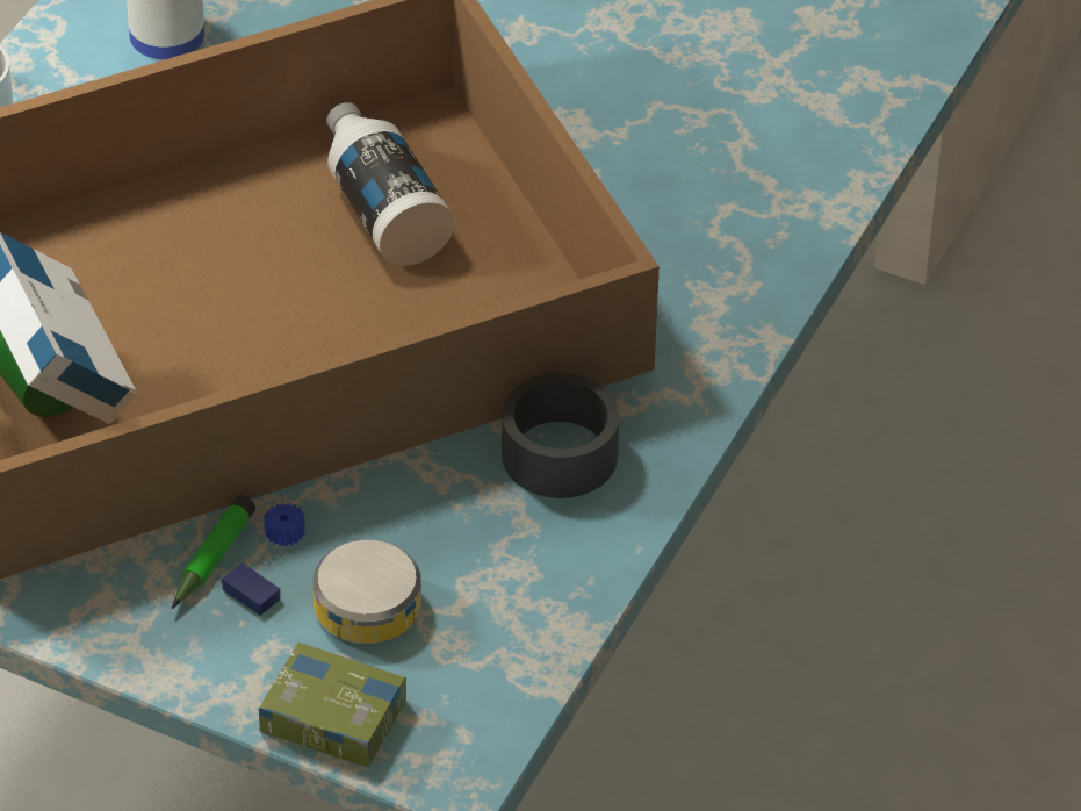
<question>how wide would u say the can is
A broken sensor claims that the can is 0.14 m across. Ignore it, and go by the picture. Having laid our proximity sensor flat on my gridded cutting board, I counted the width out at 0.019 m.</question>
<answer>0.08 m</answer>
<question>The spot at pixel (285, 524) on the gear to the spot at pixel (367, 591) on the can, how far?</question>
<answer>0.11 m</answer>
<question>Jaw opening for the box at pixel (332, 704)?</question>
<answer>0.1 m</answer>
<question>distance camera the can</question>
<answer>3.23 m</answer>
